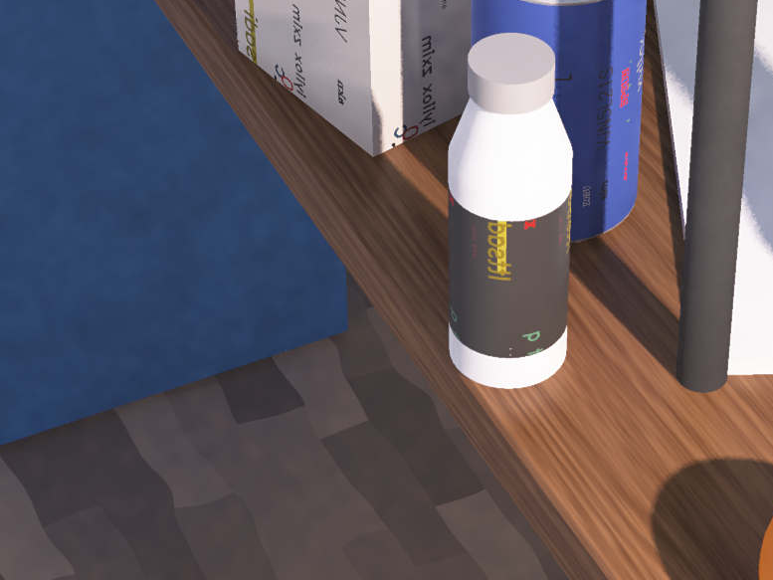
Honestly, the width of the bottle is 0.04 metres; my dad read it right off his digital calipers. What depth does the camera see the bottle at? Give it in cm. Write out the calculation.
Physical size = 4.0 cm (your figure)
Edges: (449, 210), (570, 210)
Size in pixels = 570 - 449 = 121 px
Focal length ~ 2770 px
Distance from the camera = focal length * physical size / size in pixels = 2770 * 4.0 / 121 = 91.6 cm
